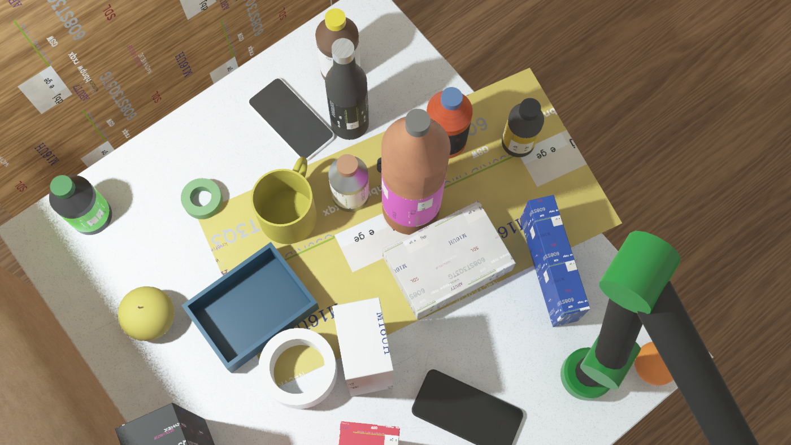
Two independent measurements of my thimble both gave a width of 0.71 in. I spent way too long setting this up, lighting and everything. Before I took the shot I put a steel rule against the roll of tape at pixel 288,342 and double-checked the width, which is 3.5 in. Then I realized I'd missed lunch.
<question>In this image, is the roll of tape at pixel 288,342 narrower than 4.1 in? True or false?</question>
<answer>true</answer>
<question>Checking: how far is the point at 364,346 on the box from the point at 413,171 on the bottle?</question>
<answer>7.2 in</answer>
